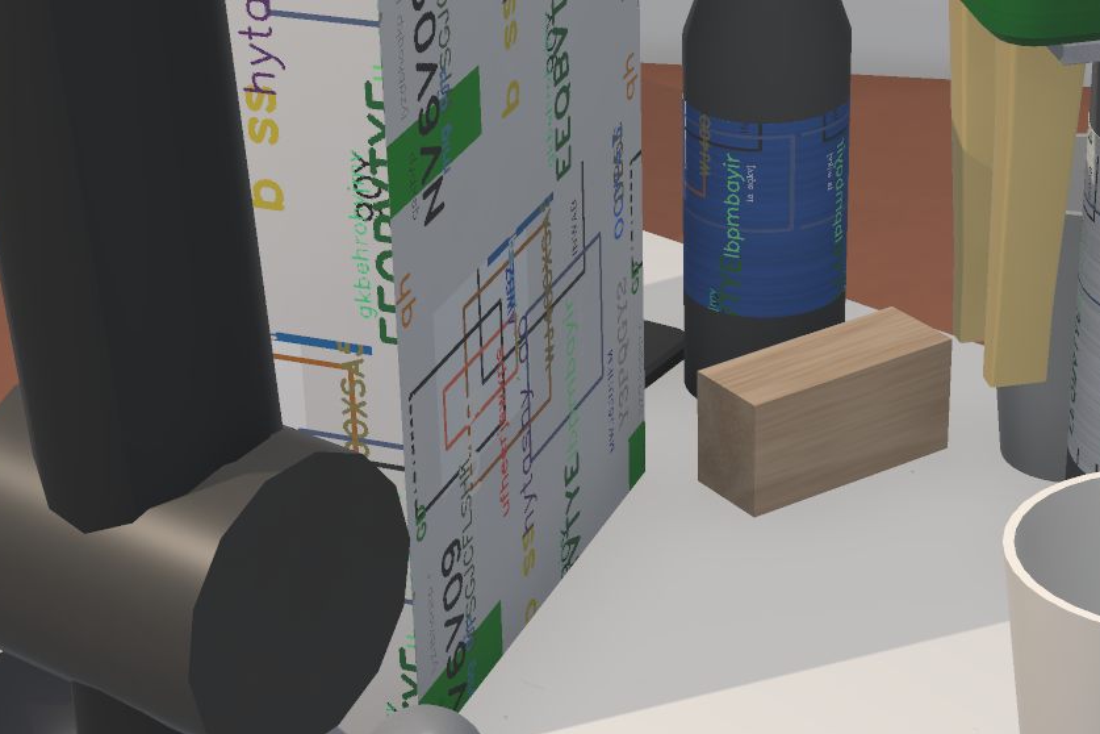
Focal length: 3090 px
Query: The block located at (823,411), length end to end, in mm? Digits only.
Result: 95
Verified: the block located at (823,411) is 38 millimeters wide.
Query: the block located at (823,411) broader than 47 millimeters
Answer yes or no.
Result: no
